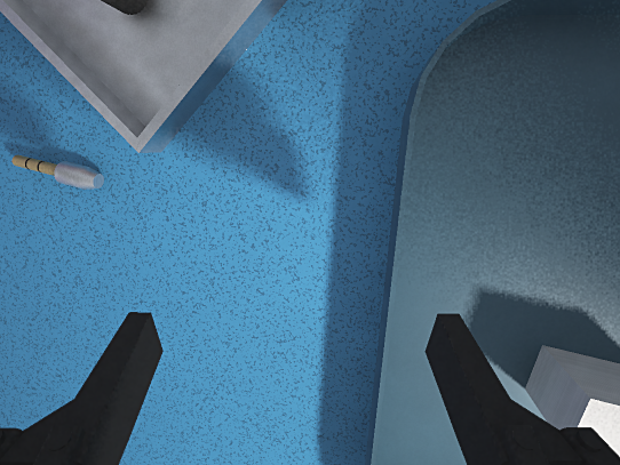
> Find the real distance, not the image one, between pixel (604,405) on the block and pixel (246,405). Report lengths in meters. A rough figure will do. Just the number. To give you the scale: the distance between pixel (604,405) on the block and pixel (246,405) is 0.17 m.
0.17
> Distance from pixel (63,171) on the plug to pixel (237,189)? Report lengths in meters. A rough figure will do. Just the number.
0.09
